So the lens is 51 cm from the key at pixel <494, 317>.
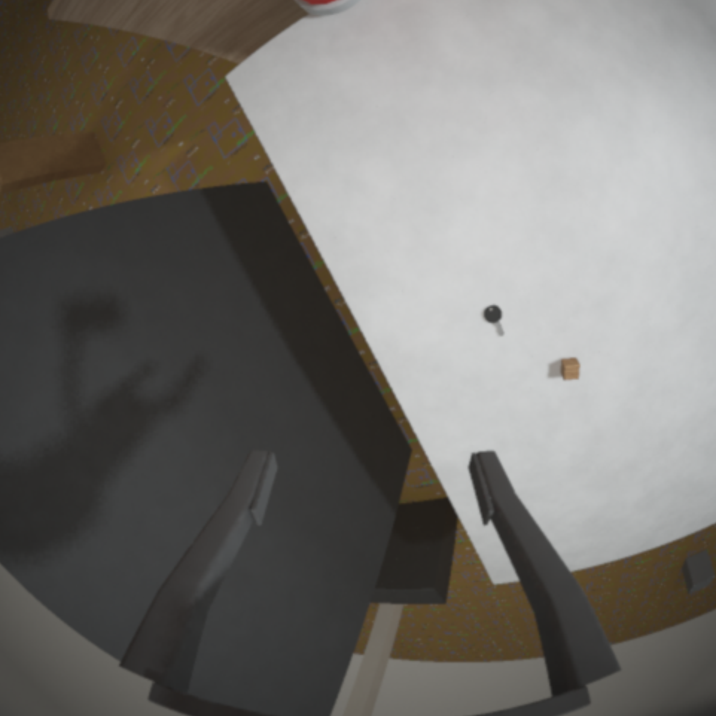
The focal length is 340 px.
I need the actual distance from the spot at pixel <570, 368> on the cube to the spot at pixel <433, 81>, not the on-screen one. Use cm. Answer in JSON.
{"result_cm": 48.6}
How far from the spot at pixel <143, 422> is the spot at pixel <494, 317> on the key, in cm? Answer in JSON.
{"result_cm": 71}
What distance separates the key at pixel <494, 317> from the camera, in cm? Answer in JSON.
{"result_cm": 51}
